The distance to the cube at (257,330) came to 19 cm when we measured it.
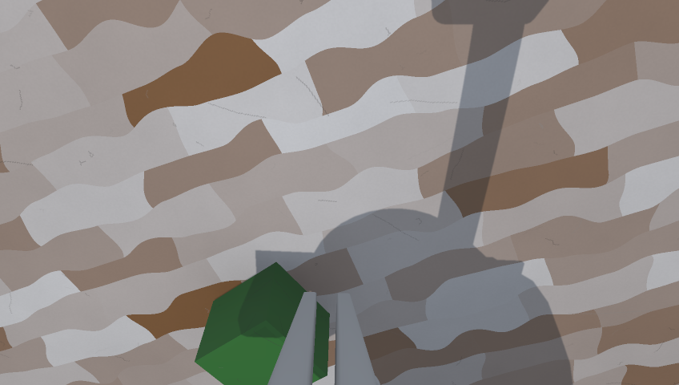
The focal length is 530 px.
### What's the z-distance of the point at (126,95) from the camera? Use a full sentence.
Relative to the camera, the point at (126,95) sits at a depth of 18.3 cm.

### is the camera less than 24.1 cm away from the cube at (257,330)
Yes

